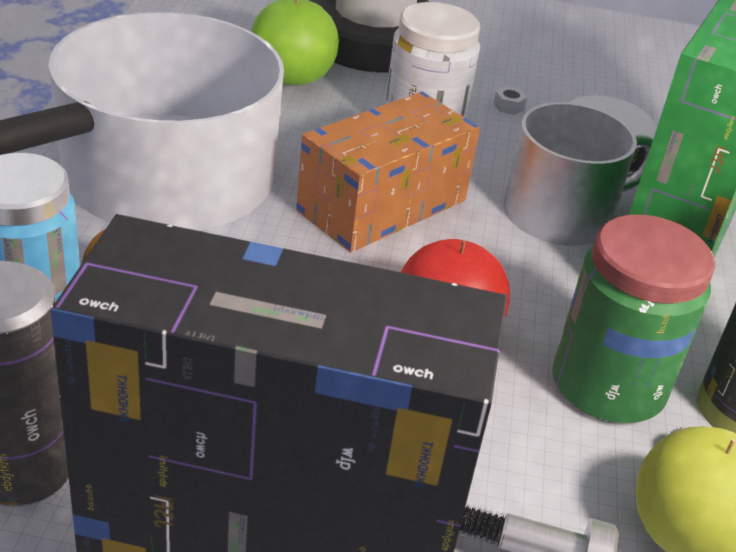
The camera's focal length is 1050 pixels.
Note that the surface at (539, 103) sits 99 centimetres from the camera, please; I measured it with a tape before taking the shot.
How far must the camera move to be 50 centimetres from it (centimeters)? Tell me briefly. It works out to 49 centimetres.
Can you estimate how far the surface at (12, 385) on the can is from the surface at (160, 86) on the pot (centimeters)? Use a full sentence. Measured point to point, the surface at (160, 86) on the pot and the surface at (12, 385) on the can are 42.2 centimetres apart.
